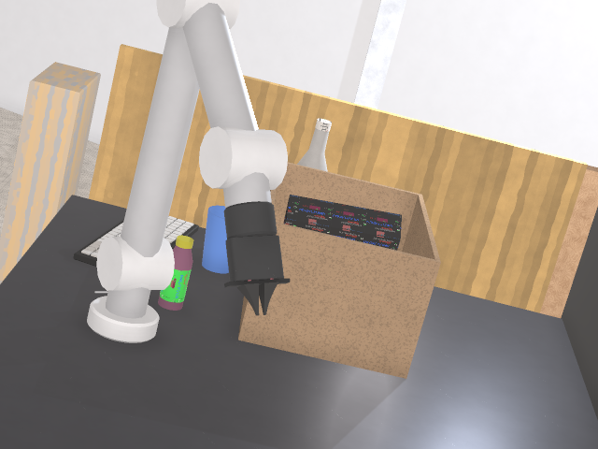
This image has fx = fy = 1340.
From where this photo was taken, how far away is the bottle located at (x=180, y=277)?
Around 2.35 m.

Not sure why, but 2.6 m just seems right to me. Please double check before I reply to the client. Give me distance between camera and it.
Estimated at 2.35 m.

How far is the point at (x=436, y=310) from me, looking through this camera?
I'd estimate 2.7 m.

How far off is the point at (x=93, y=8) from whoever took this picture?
It's roughly 5.48 m from the lens.

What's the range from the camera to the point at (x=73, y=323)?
I'd say 2.21 m.

